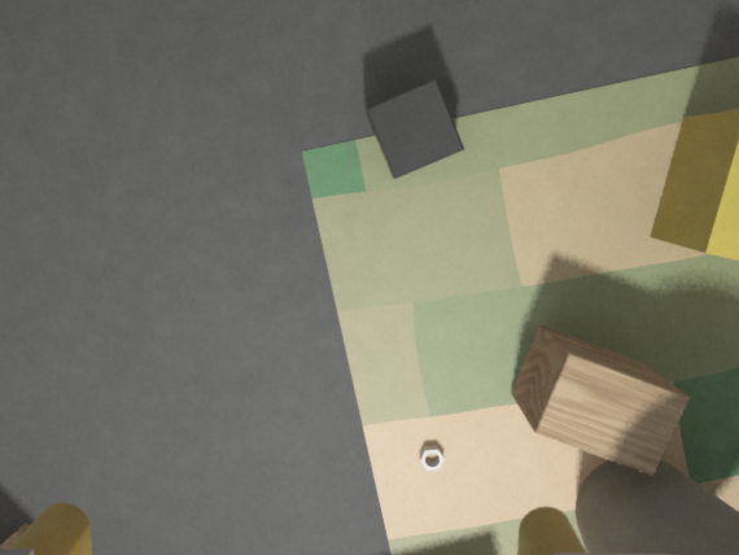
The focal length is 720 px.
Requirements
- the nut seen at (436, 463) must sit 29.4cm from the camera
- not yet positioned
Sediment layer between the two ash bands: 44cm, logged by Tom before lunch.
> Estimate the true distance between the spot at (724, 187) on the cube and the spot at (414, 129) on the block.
11.4cm
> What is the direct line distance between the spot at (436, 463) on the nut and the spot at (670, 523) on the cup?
10.4cm
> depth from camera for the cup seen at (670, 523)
25.9cm
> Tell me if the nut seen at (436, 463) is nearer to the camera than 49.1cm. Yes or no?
yes
